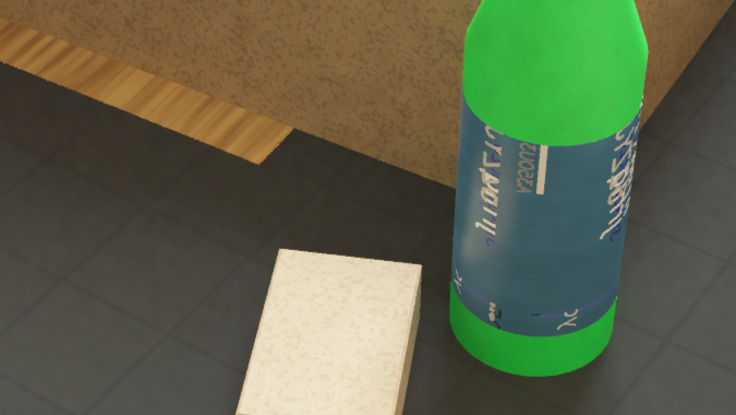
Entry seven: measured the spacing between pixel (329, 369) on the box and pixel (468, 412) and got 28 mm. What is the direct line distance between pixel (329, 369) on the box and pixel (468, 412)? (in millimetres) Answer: 28
